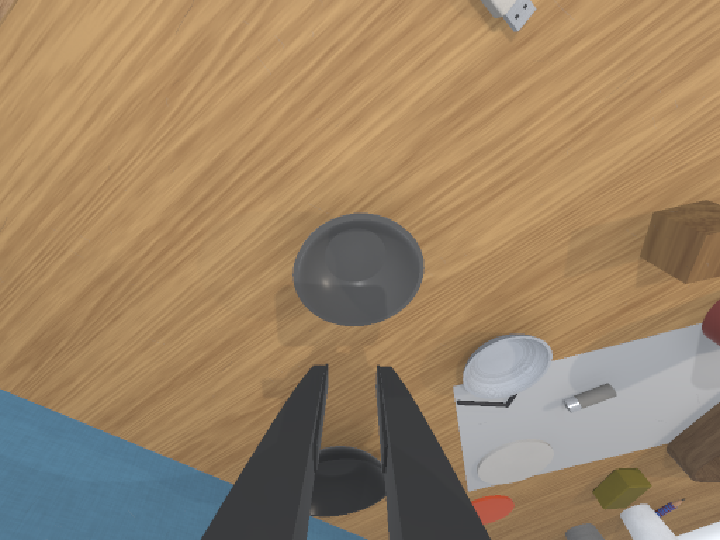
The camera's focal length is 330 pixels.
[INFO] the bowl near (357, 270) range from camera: 244 mm
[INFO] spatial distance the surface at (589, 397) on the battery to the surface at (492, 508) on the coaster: 267 mm
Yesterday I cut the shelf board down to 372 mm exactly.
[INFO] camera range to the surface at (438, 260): 252 mm
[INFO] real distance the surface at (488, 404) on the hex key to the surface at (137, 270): 349 mm
